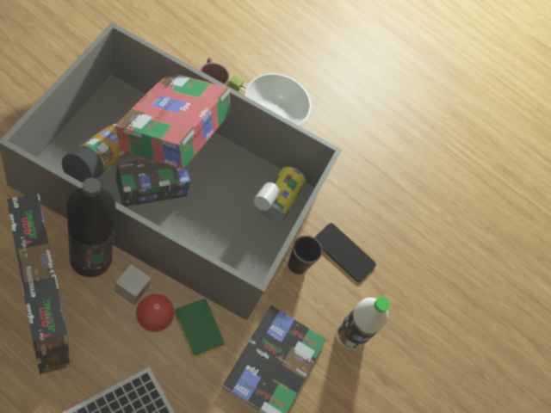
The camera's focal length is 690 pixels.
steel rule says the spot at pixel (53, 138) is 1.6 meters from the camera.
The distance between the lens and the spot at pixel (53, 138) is 1.6 meters.
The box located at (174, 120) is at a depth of 1.46 meters.
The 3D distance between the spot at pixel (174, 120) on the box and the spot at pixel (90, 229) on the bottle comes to 0.32 meters.
